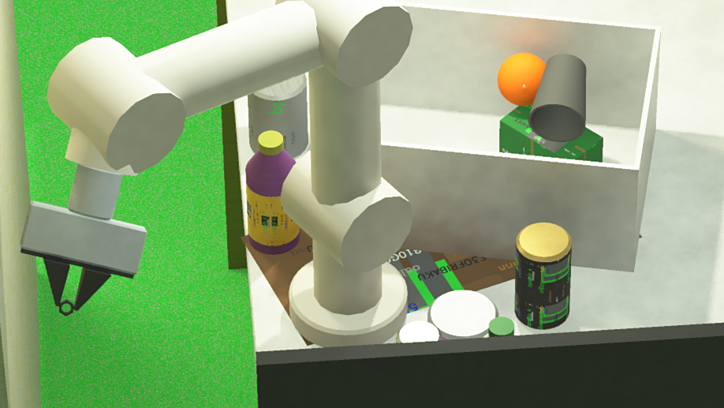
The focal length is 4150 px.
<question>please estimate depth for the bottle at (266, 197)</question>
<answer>approximately 4.99 m</answer>
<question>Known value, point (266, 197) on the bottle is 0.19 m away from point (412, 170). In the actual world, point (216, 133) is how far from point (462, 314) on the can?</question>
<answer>approximately 1.32 m</answer>
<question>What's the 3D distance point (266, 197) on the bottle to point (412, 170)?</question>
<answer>0.19 m</answer>
